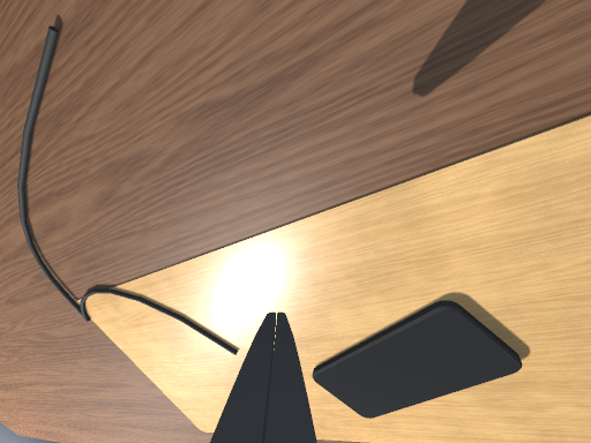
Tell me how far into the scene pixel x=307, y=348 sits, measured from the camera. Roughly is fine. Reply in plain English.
In camera coordinates, pixel x=307, y=348 has a depth of 25 centimeters.
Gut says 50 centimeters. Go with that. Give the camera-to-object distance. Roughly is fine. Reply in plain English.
The scene depth at pixel x=307, y=348 is 25 centimeters.
